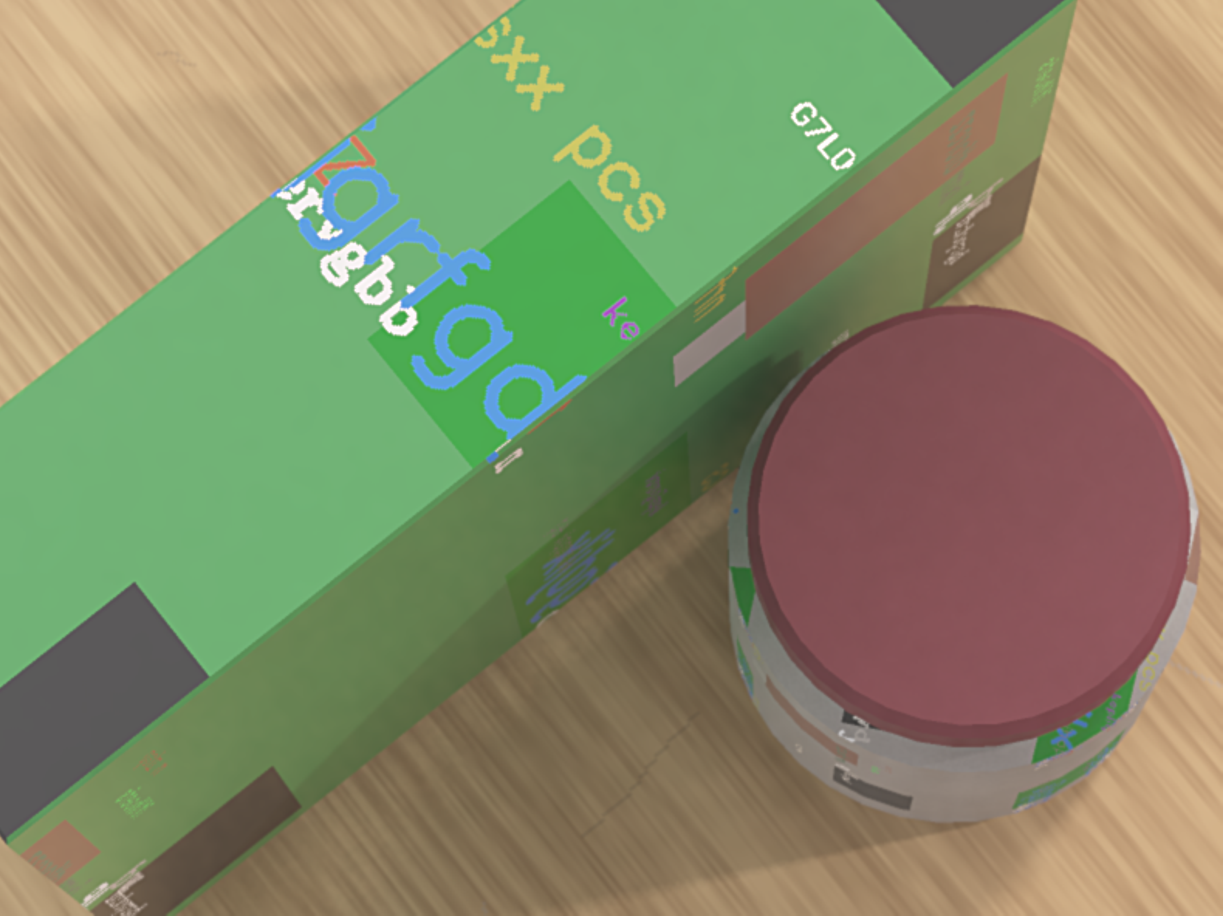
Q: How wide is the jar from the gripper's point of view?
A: 8 cm
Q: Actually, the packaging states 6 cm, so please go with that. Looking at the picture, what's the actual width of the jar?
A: 6 cm
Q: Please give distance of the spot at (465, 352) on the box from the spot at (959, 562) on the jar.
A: 8 cm
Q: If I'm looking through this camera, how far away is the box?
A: 56.4 cm
